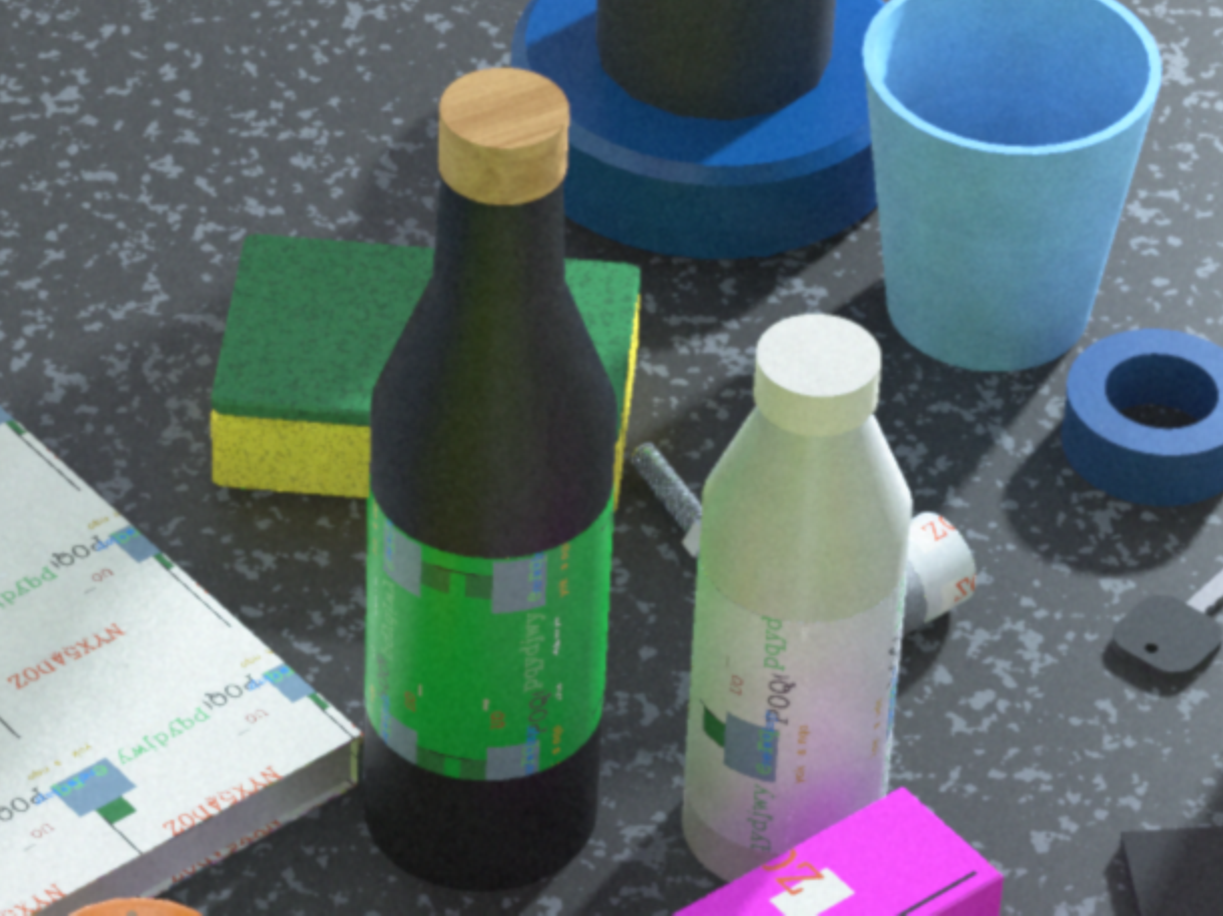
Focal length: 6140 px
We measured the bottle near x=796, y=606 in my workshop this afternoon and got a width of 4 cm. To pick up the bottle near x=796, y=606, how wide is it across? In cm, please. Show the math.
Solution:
Physical span ≈ 4.0 cm (your figure)
So the width is 4.0 cm.
